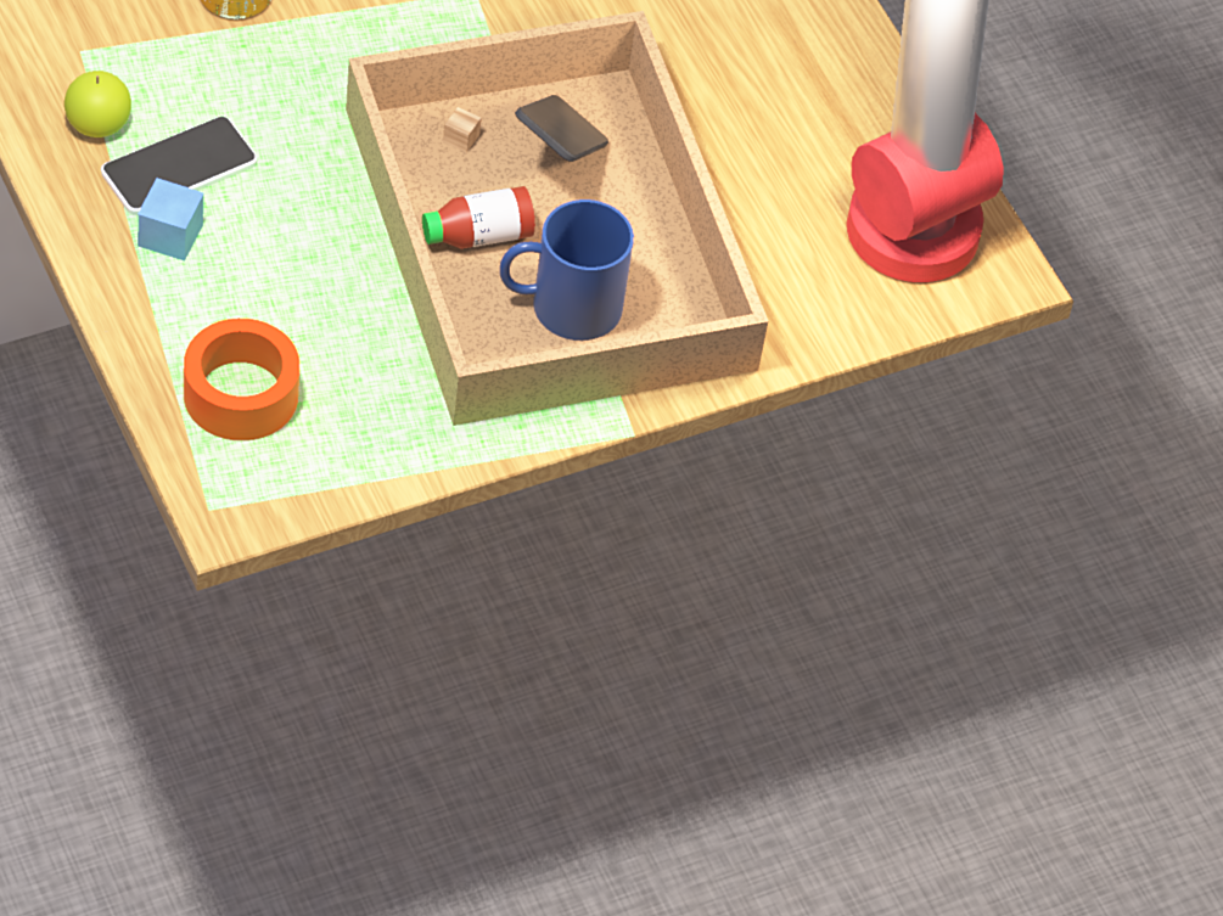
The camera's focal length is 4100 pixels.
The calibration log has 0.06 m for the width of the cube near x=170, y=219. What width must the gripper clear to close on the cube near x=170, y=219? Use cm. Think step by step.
Real span = 6.0 cm (as stated)
There's nothing to calculate: the width is 6.0 cm.
